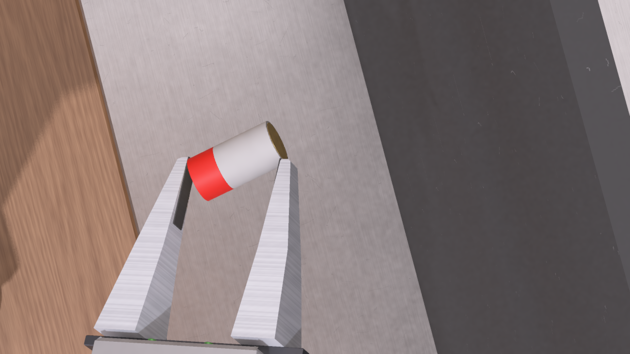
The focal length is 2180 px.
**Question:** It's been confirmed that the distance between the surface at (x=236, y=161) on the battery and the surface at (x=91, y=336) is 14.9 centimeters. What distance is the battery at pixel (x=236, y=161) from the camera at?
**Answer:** approximately 142.9 centimeters

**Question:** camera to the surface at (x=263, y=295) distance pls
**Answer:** approximately 137.5 centimeters

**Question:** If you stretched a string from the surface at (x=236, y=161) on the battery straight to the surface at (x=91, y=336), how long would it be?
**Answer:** 14.9 centimeters

